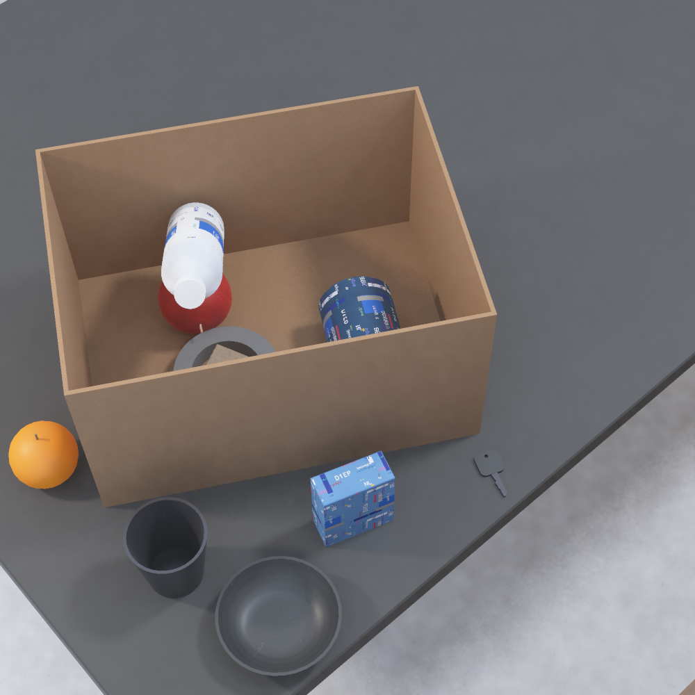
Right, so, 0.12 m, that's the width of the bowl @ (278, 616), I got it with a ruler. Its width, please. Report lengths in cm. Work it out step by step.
Physical size ~ 12.0 cm (your figure)
Answer: 12.0 cm
